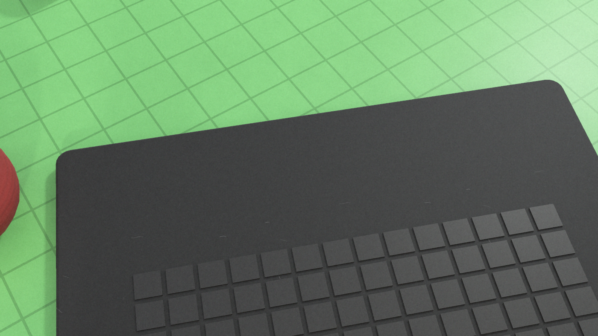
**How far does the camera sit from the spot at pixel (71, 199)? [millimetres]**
Maybe 437 millimeters.

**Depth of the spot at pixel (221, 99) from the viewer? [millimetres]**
It's about 497 millimeters away.

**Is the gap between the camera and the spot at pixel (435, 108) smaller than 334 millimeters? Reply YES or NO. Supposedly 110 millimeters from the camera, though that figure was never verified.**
NO

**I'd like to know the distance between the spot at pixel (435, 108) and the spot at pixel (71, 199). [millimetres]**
Close to 249 millimeters.

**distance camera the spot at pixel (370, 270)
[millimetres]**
The camera is 411 millimeters from the spot at pixel (370, 270).

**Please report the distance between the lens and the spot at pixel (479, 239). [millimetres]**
It's about 424 millimeters away.

